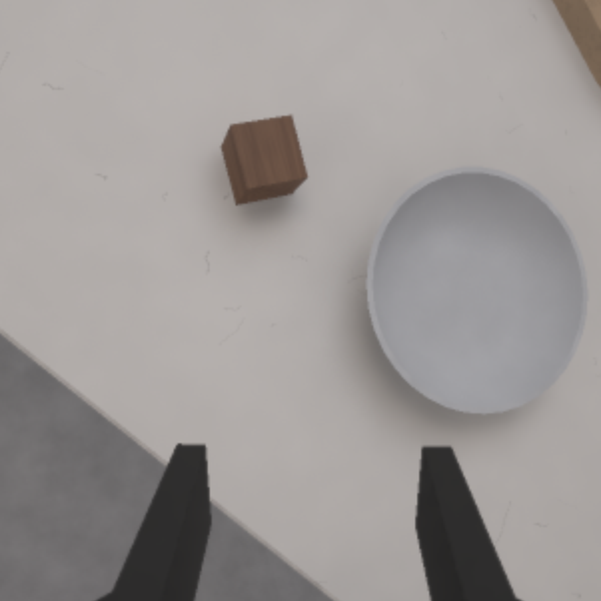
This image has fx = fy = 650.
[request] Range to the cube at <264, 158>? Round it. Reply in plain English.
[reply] Around 30 cm.
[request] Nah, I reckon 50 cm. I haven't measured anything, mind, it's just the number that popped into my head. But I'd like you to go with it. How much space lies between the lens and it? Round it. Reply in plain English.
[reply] I'd say 30 cm.
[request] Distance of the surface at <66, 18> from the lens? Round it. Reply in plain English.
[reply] Roughly 31 cm.
